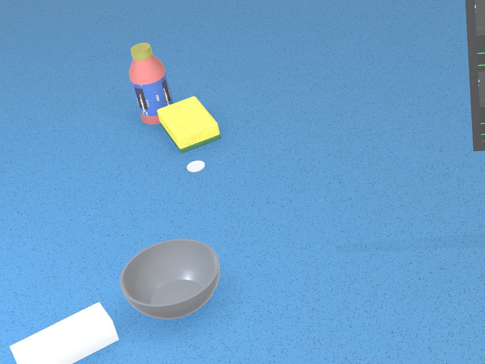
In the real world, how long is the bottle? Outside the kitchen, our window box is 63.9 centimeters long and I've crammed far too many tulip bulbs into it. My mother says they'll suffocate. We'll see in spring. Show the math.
Depth ≈ 145.3 cm
Edges: (139, 43), (157, 110)
Apparent size = sqrt((157 - 139)^2 + (110 - 43)^2) = 69 px
Focal length ≈ 980 px
Physical size = depth * apparent size / focal length = 145.3 * 69 / 980 = 10.2 cm
